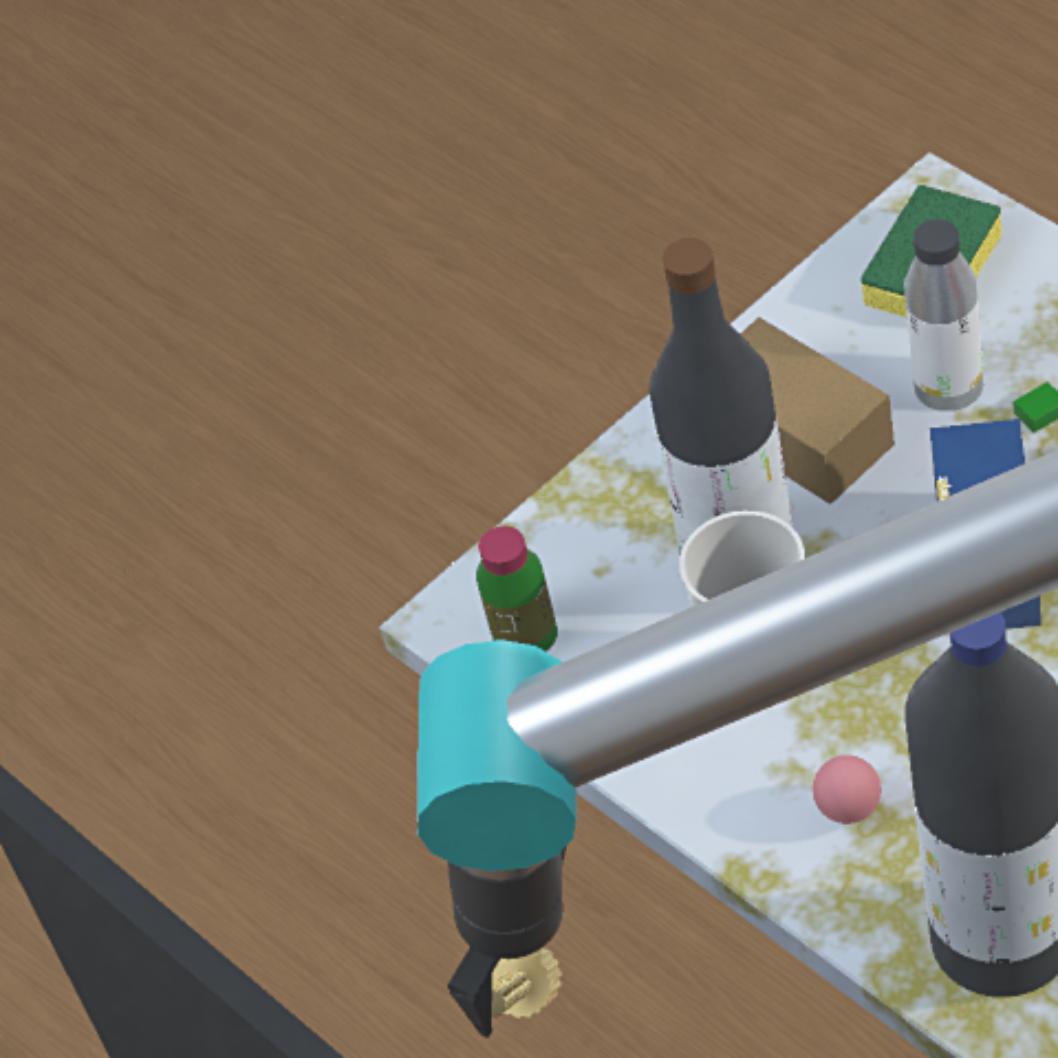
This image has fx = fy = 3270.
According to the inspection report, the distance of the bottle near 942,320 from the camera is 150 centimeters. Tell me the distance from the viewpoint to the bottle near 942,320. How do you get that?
Distance from the camera: about 150.0 cm (from the question)
Answer: 150.0 cm
